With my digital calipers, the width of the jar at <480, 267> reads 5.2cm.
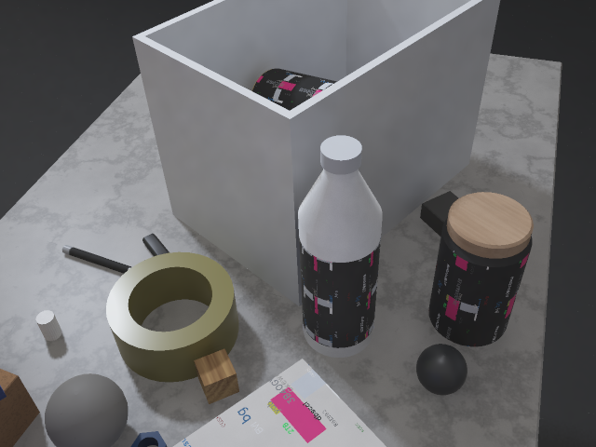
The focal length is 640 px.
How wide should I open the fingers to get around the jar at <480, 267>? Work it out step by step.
True size = 5.2 cm (your figure)
No estimate is needed, so the answer is 5.2 cm.
